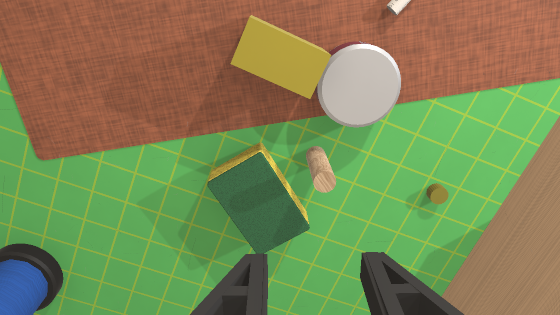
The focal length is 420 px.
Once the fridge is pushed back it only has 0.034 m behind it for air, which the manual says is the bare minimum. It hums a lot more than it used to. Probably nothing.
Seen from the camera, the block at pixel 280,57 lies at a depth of 0.382 m.
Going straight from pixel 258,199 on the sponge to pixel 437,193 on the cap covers 0.211 m.
